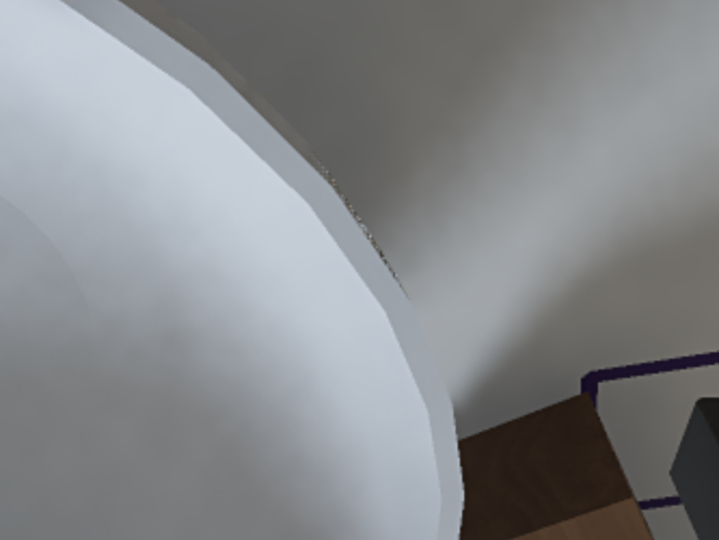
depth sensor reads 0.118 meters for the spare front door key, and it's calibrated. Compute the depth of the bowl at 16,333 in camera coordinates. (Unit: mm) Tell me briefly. It's roughly 161 millimeters from the lens.
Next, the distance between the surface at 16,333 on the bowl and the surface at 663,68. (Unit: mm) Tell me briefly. roughly 119 millimeters
